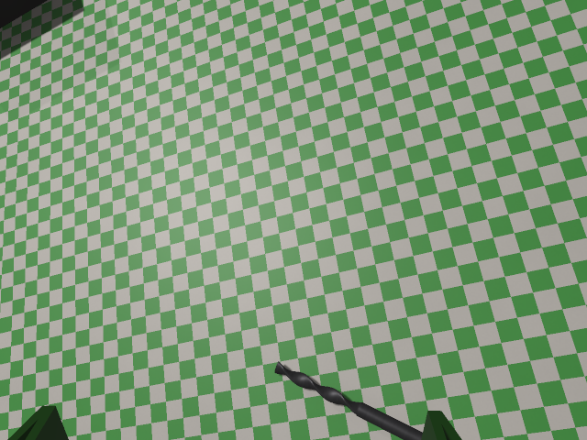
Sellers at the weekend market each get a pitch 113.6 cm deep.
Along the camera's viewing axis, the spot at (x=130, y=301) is 24.9 cm out.
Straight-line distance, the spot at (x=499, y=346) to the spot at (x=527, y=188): 6.4 cm.
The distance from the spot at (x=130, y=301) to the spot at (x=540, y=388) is 18.2 cm.
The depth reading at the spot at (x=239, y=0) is 28 cm.
